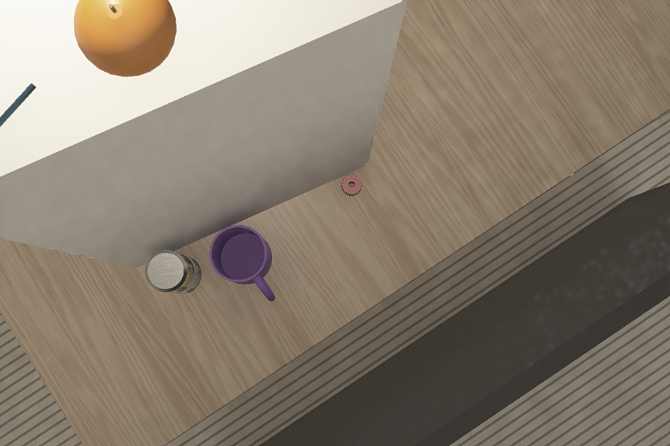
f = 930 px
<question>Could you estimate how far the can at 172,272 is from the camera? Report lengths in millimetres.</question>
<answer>1150</answer>
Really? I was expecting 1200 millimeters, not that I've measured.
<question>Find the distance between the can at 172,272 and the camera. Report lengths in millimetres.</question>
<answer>1150</answer>
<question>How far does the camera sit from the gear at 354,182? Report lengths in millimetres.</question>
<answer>1279</answer>
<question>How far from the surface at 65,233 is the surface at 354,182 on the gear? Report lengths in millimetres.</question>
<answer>512</answer>
